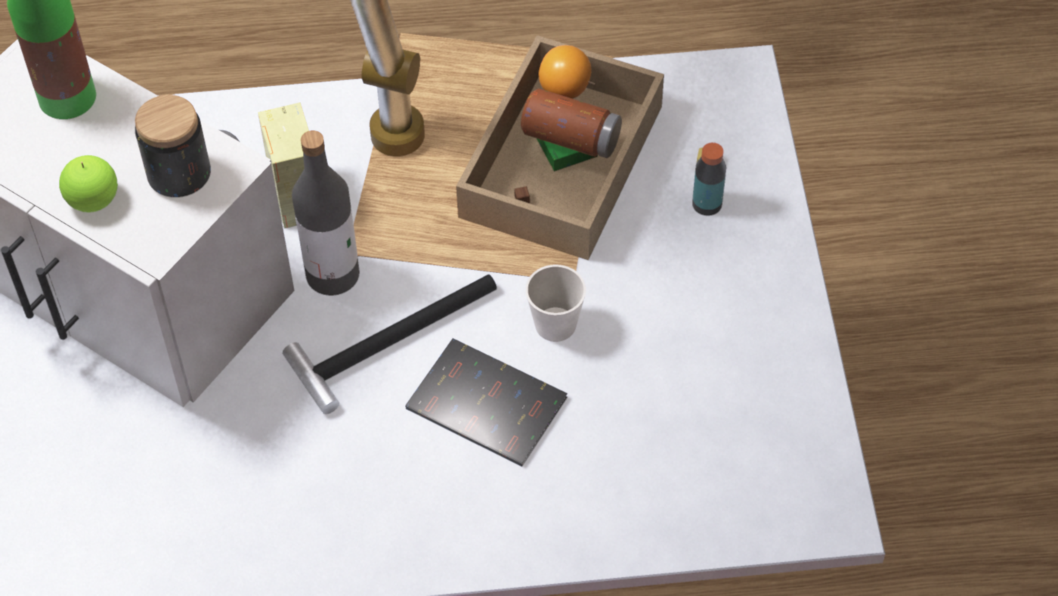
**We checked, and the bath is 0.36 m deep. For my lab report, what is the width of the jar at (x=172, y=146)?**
Approximately 0.08 m.

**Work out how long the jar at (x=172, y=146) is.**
Approximately 0.13 m.

